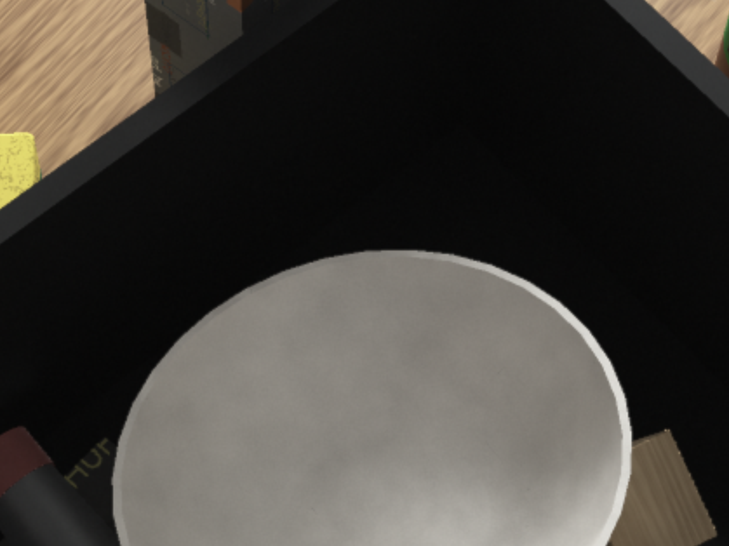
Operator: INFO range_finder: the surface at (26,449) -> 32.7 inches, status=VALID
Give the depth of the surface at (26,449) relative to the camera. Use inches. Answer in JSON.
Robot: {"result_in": 32.7}
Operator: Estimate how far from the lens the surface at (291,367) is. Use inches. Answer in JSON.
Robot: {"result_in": 34}
